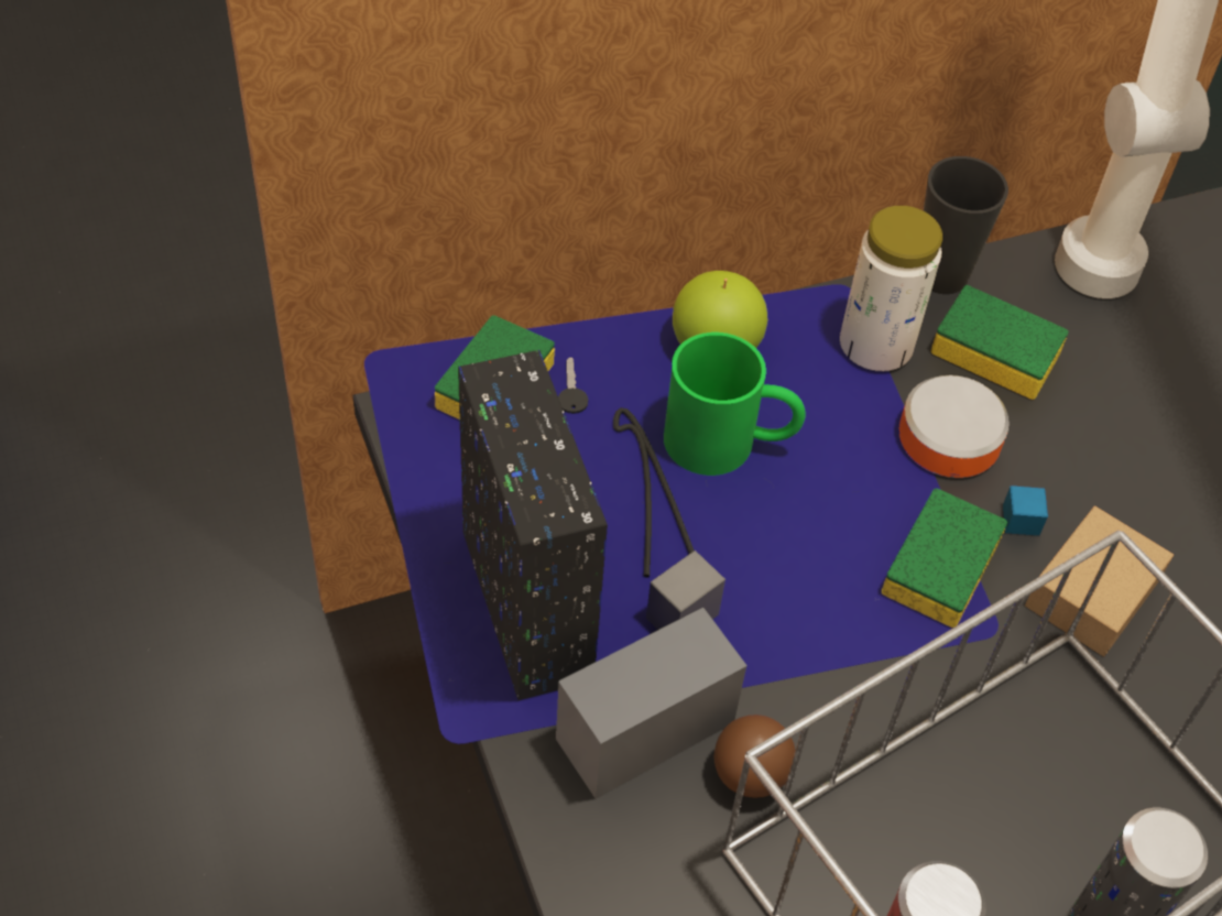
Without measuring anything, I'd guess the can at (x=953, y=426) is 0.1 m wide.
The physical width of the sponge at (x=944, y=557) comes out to 0.06 m.
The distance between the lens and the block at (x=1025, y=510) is 1.34 m.
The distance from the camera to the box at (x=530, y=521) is 1.08 m.
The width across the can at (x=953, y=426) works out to 0.08 m.
